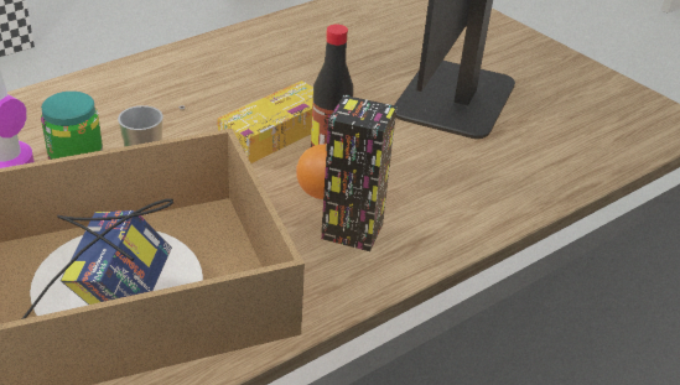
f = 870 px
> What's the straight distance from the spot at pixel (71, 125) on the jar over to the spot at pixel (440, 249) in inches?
21.7 inches.
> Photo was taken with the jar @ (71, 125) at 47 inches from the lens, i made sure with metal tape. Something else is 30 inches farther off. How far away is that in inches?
77 inches.
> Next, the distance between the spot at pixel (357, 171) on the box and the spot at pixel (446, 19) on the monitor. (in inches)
11.6 inches.
